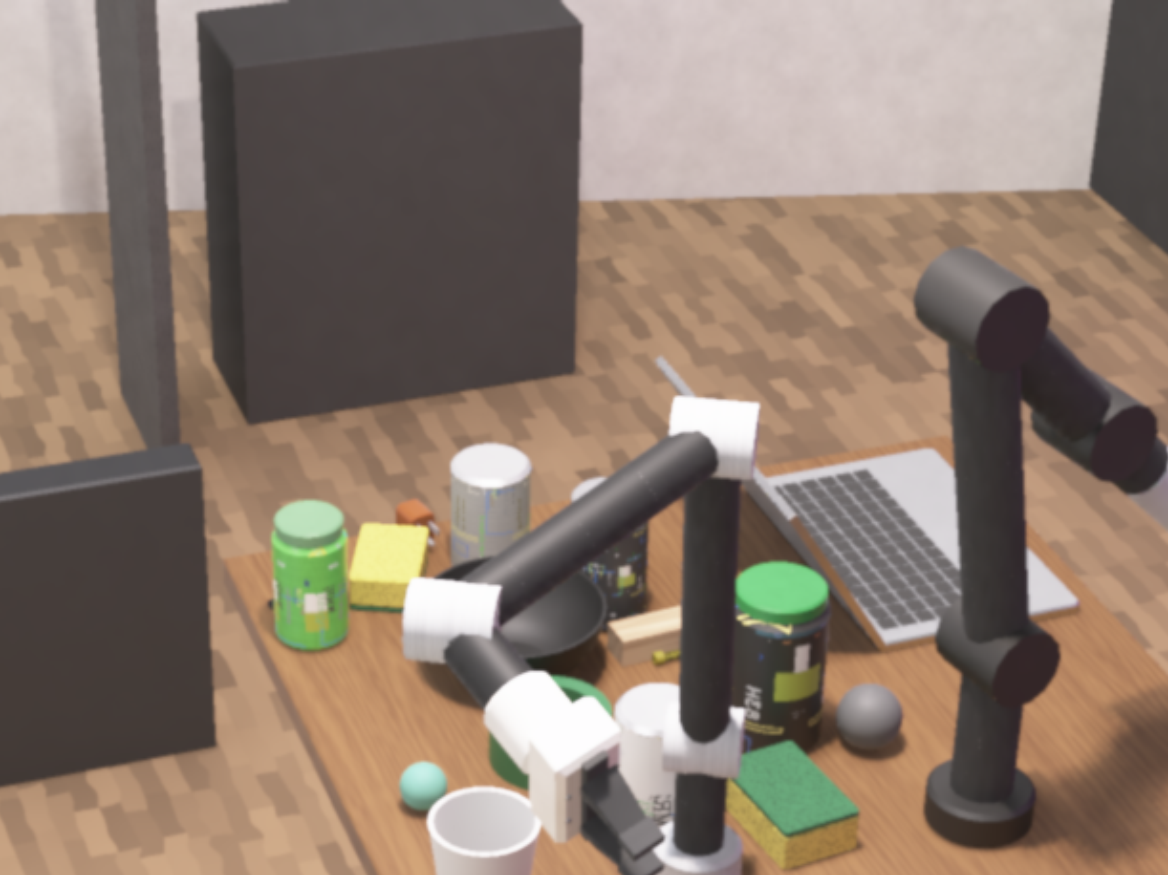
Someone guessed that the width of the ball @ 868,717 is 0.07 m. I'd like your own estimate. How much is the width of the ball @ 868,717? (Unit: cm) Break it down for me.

Distance: about 258.3 cm
Edge pixels: (838, 716), (901, 716)
Size in the image = 901 - 838 = 63 px
Focal length: about 3040 px
True size = distance * size in the image / focal length = 258.3 * 63 / 3040 = 5.4 cm
